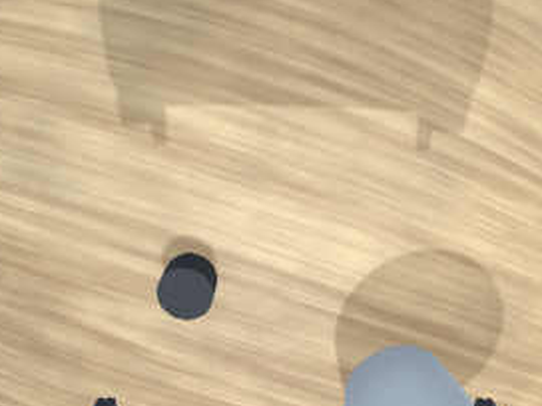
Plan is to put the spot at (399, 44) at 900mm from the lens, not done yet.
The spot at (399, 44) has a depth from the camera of 217mm.
